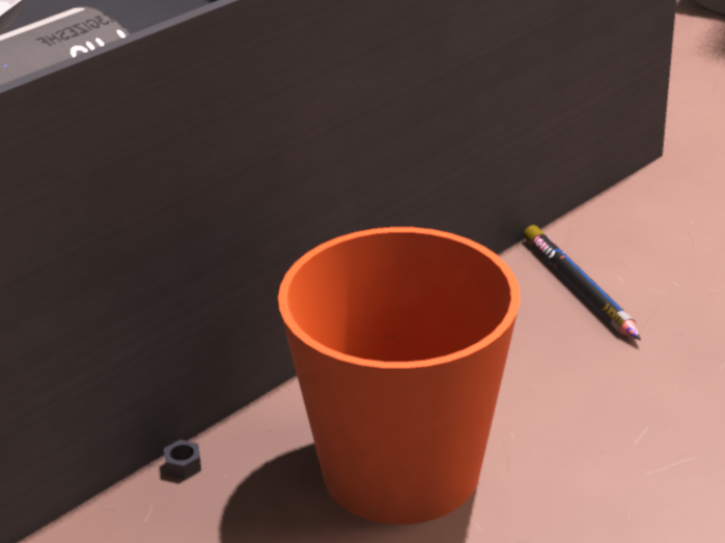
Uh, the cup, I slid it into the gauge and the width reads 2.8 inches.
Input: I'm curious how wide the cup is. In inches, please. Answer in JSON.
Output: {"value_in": 2.8}
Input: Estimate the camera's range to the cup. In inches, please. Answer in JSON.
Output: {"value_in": 19.7}
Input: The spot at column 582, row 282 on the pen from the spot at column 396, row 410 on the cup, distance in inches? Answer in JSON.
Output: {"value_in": 6.7}
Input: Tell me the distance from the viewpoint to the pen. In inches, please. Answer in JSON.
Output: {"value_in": 25.6}
